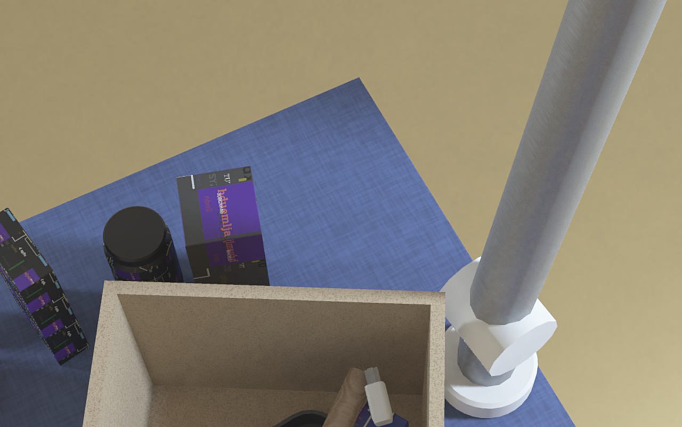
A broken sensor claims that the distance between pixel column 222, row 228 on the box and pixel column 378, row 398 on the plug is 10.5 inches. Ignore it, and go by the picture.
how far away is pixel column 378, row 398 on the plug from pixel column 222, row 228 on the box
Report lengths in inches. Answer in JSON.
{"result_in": 8.3}

